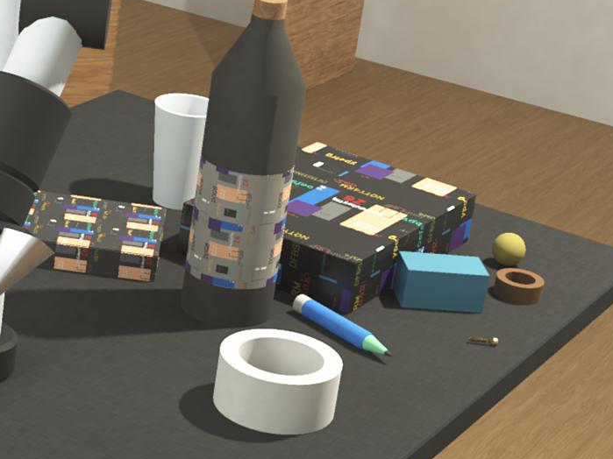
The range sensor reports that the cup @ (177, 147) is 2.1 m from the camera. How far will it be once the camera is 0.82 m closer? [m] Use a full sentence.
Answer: Going by the figure you gave, it's 1.28 m.
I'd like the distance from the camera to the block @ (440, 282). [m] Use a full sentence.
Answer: The distance between the lens and the block @ (440, 282) is 1.98 m.
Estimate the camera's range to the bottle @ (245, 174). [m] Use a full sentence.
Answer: In camera coordinates, the bottle @ (245, 174) has a depth of 1.82 m.
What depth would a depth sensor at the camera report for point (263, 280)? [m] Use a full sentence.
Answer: The camera is separated from point (263, 280) by 1.87 m.
